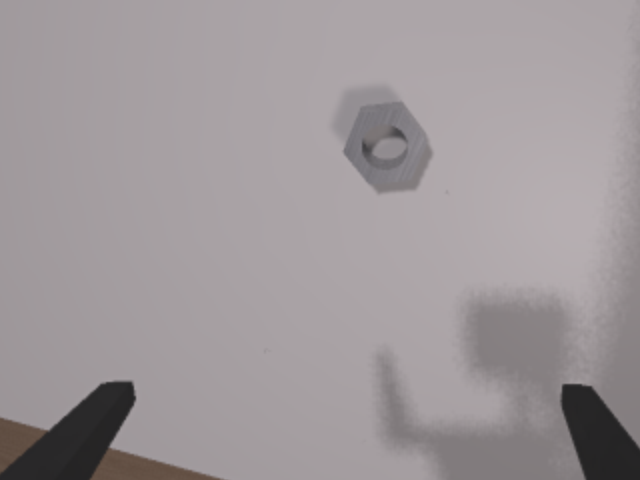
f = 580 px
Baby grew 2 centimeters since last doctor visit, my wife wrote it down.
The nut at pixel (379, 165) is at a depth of 31 centimeters.
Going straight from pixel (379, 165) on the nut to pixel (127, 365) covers 21 centimeters.
